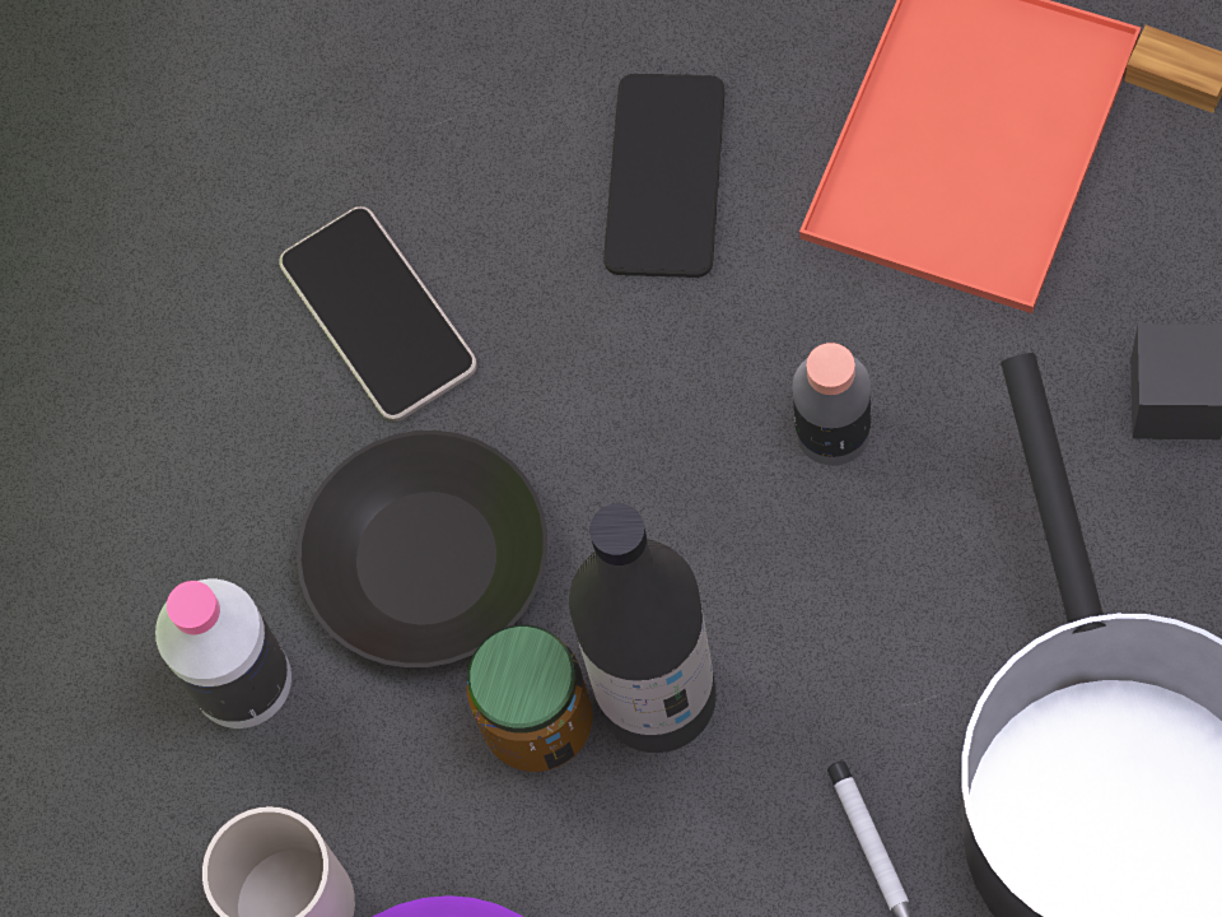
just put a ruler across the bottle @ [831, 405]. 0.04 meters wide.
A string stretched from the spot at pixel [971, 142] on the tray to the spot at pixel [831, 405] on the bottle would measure 0.22 meters.
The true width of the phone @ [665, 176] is 0.06 meters.
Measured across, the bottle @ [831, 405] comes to 0.04 meters.
